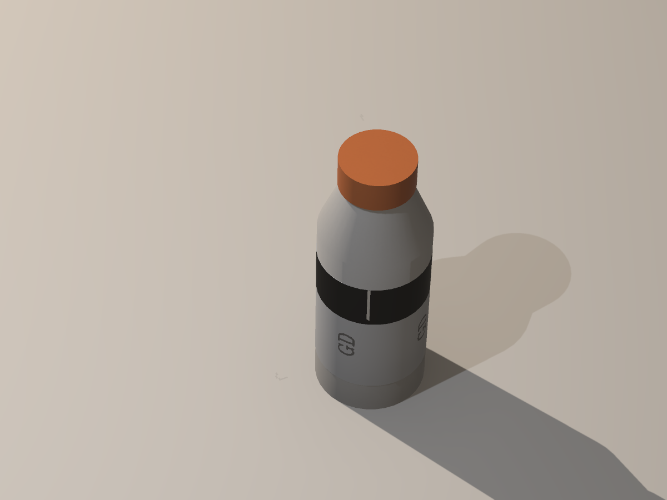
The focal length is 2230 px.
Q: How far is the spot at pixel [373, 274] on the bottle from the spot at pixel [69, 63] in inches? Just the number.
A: 10.2
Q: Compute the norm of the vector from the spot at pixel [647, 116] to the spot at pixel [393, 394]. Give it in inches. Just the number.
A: 8.2
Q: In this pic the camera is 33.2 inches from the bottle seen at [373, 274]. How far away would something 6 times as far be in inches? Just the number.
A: 199.2
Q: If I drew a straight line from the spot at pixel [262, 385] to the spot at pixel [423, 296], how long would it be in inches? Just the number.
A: 3.4
